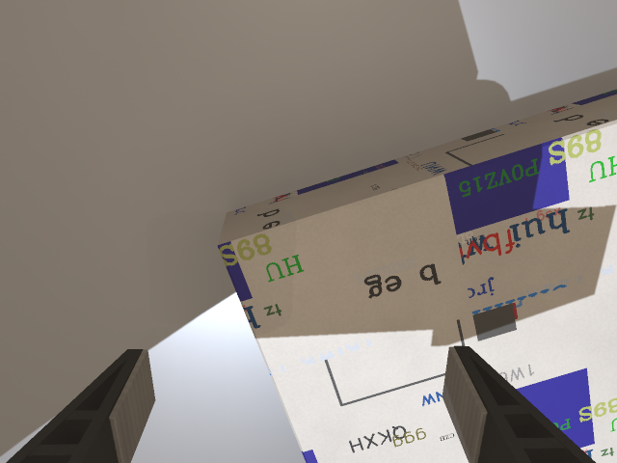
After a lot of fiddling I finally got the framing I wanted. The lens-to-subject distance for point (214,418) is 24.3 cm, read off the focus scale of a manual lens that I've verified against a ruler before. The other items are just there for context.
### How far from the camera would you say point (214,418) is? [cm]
24.3 cm

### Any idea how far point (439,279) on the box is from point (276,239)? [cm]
6.4 cm

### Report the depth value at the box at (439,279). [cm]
17.9 cm

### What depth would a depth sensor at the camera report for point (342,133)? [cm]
19.7 cm

